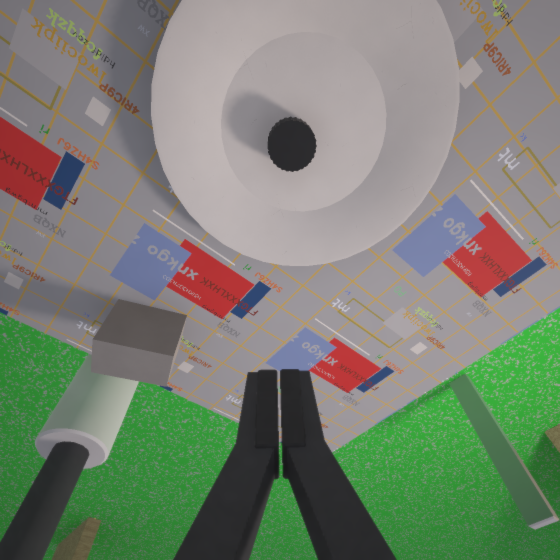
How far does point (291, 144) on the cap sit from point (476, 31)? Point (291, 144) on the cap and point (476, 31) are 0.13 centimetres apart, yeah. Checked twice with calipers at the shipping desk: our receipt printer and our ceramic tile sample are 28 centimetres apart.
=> That 0.13 centimetres doesn't fit this picture. I'd estimate 14.1 centimetres.
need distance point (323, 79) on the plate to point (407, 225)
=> roughly 13.9 centimetres
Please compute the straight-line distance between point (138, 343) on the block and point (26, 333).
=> roughly 127 centimetres
